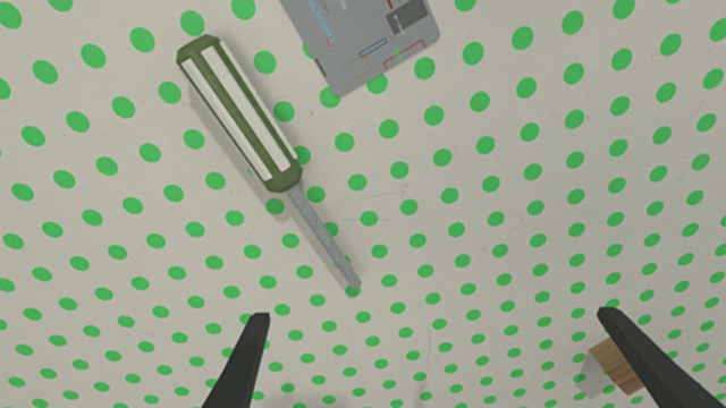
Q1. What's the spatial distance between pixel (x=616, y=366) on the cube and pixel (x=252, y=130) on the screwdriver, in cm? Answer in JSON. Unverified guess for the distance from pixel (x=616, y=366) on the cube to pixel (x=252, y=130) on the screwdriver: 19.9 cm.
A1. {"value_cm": 27.1}

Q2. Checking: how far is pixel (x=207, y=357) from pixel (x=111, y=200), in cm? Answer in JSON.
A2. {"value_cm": 11.9}

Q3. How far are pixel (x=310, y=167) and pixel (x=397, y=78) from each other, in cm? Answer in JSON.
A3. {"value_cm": 6}

